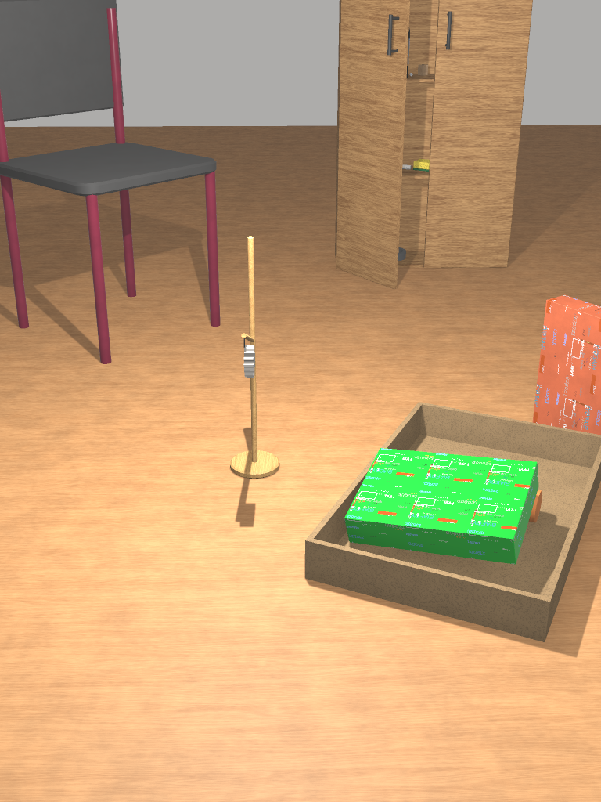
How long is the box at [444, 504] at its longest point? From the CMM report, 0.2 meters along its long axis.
0.2 meters
